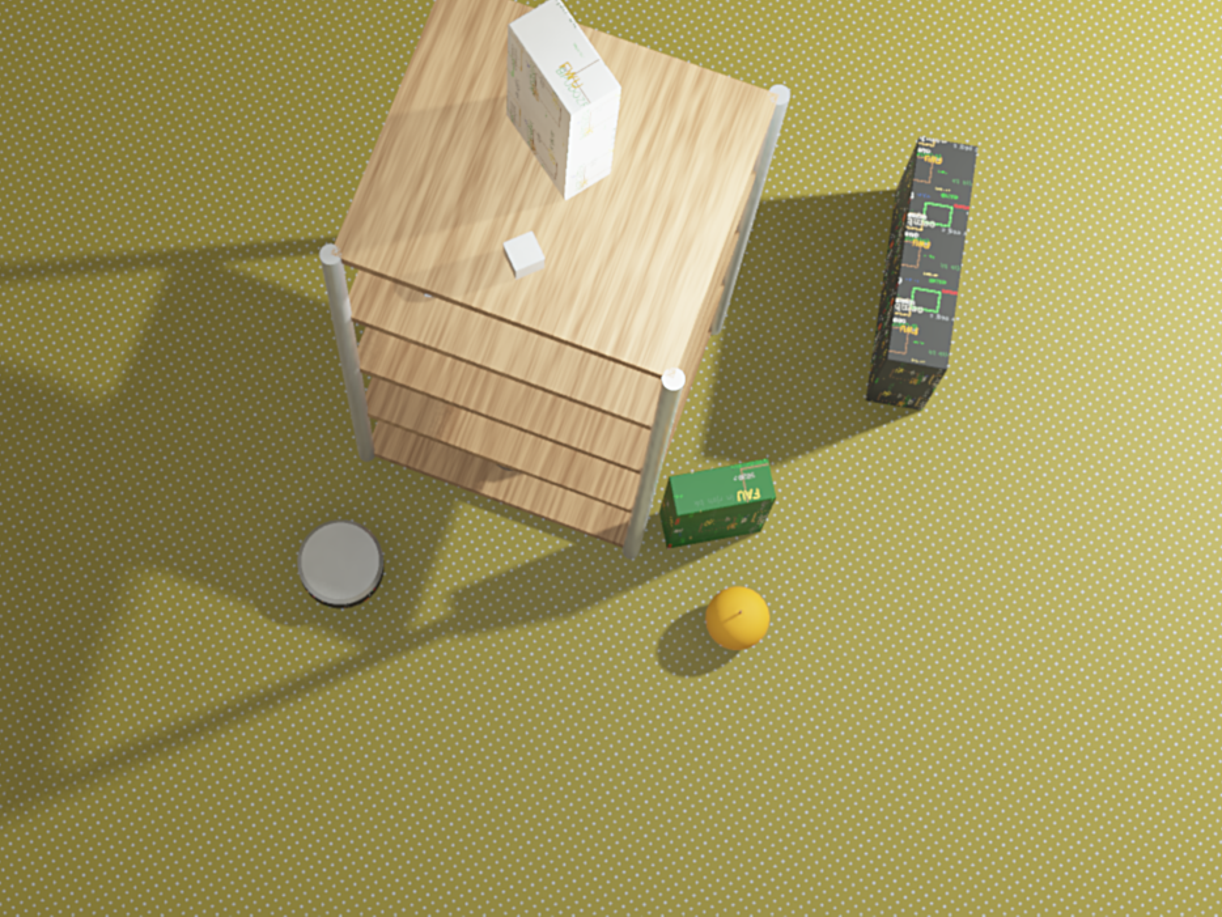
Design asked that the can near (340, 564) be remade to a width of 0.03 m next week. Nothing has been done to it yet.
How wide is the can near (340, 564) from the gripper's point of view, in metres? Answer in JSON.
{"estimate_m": 0.09}
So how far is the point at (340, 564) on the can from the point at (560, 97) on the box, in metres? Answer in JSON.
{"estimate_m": 0.86}
